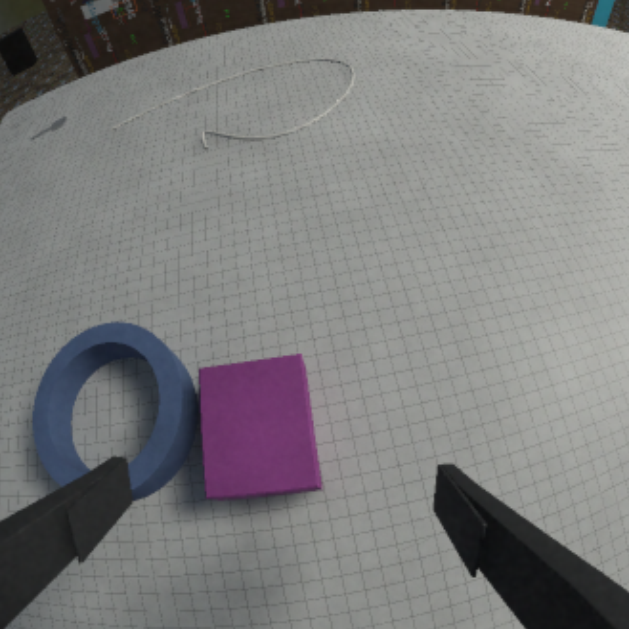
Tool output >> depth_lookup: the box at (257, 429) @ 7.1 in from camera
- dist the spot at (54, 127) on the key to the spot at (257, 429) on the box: 16.6 in.
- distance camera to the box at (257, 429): 7.1 in.
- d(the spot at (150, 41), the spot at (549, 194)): 31.1 in.
